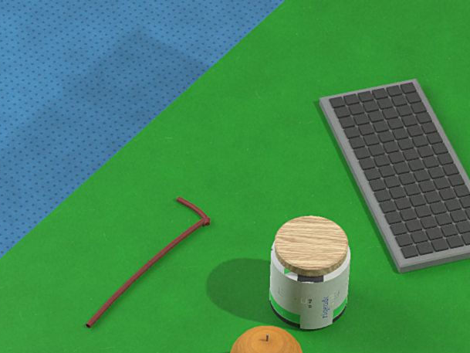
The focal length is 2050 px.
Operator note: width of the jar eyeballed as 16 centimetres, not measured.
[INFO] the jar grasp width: 9 centimetres
